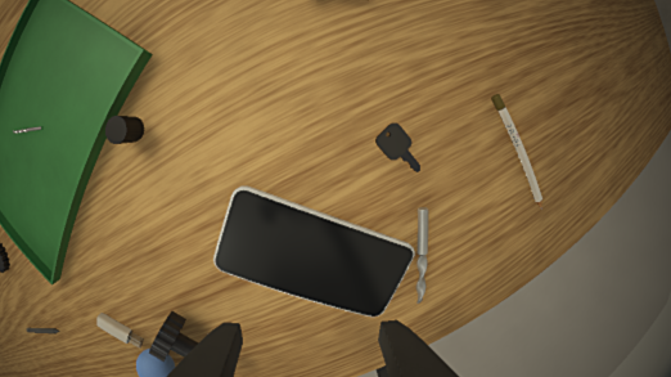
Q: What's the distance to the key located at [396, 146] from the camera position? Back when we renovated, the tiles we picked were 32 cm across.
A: 21.1 cm.
